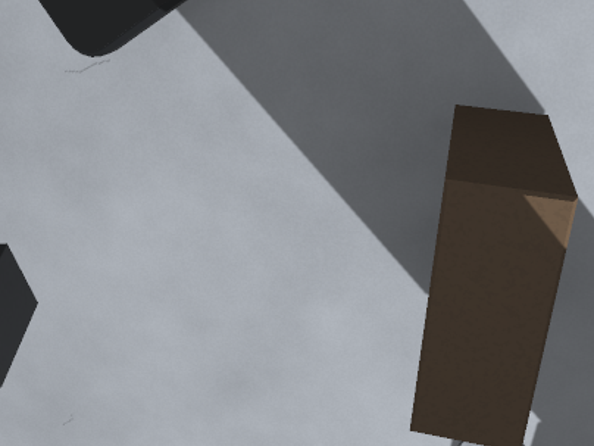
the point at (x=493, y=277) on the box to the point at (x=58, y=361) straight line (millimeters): 189
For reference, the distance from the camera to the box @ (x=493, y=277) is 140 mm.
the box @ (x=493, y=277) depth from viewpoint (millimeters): 140
